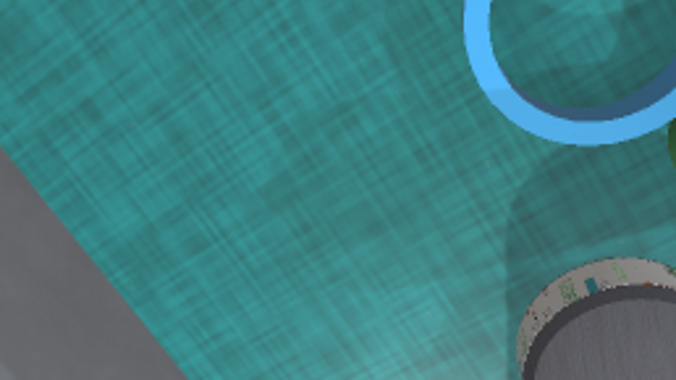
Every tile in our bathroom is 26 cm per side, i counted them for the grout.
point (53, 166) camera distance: 34 cm
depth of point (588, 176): 31 cm
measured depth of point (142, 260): 35 cm
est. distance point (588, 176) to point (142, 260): 20 cm
